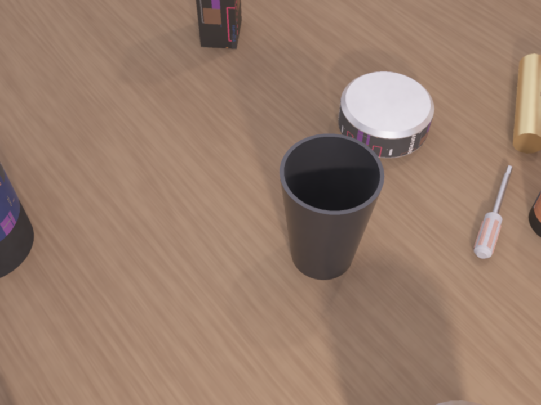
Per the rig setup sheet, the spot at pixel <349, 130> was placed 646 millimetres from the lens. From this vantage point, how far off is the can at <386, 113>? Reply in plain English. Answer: Depth: 638 millimetres.
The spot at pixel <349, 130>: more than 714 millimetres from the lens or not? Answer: no
